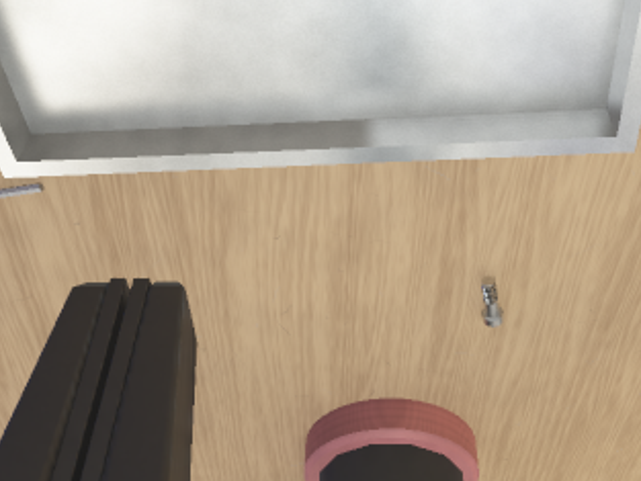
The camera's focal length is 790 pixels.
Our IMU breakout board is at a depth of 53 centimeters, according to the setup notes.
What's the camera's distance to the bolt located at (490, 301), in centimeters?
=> 33.1
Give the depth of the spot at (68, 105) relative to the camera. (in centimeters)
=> 27.5
